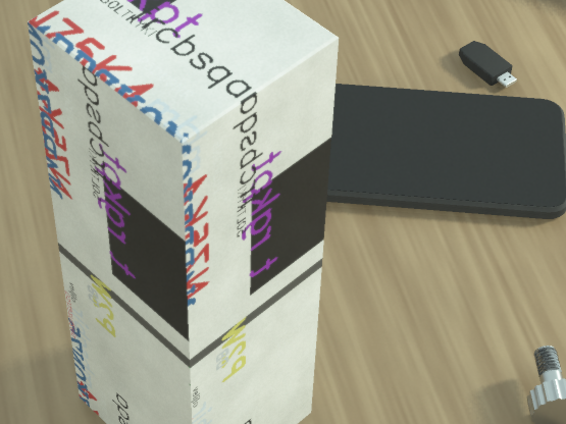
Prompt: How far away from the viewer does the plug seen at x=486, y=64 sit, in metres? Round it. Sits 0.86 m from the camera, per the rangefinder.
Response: 0.86 m.

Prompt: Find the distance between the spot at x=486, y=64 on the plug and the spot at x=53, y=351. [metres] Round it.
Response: 0.31 m.

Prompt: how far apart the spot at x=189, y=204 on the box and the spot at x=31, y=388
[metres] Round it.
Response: 0.24 m.

